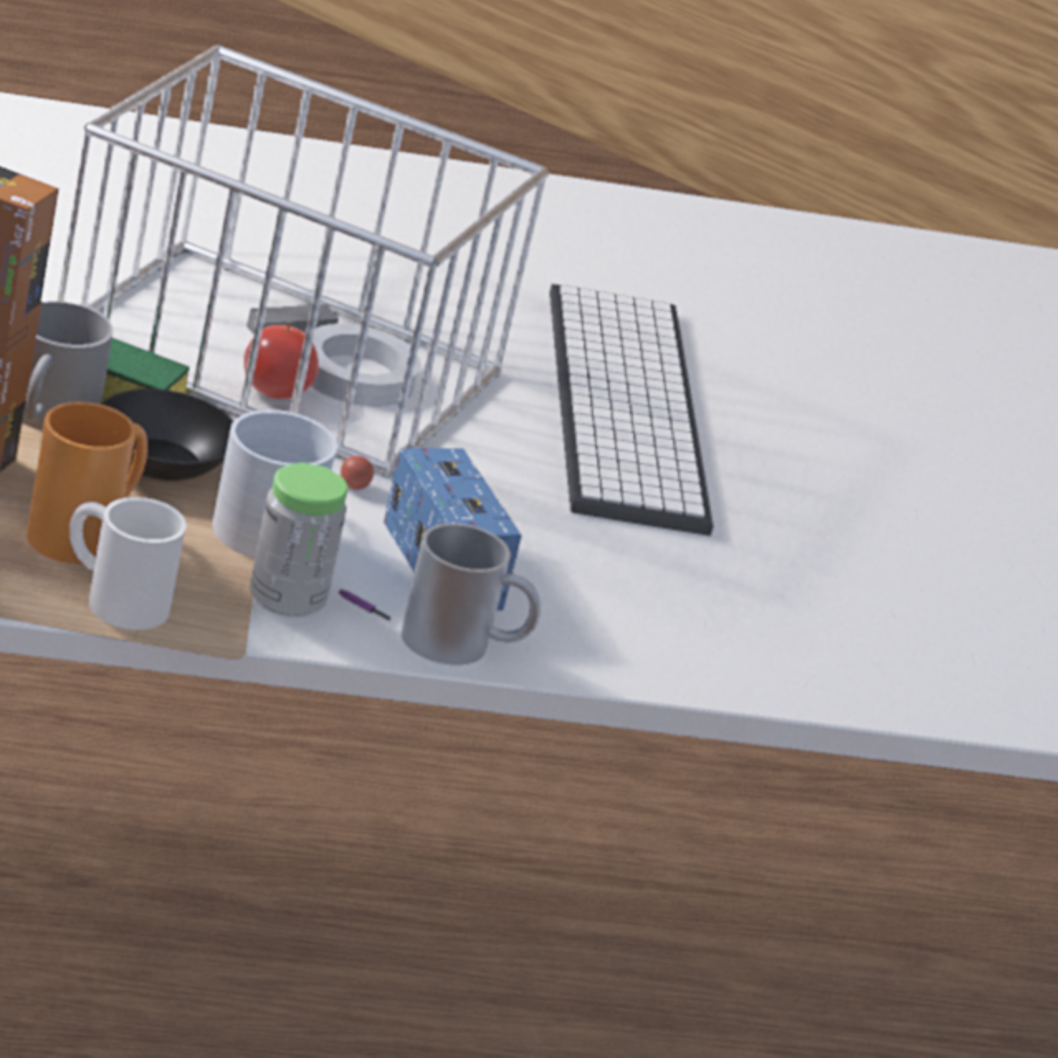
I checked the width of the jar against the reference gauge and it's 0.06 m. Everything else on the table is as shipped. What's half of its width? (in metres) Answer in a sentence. That comes to 0.03 m.
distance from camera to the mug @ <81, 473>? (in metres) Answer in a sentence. The range from the camera to the mug @ <81, 473> is 2.49 m.
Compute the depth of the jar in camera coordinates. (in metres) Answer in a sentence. The distance between the lens and the jar is 2.48 m.
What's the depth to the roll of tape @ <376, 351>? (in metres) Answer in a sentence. The roll of tape @ <376, 351> is at a depth of 2.91 m.
